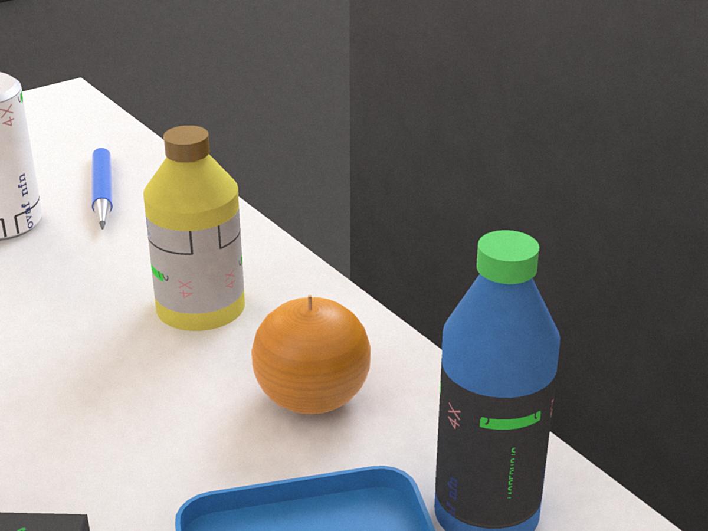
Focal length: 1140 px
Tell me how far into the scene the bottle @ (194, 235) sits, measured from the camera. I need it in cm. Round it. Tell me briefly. Roughly 77 cm.
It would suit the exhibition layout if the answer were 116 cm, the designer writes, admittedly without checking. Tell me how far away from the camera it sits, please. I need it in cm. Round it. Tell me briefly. Approximately 77 cm.
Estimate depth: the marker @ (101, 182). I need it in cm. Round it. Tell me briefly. 97 cm from the camera.
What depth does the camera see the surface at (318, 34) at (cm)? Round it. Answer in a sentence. I'd estimate 304 cm.
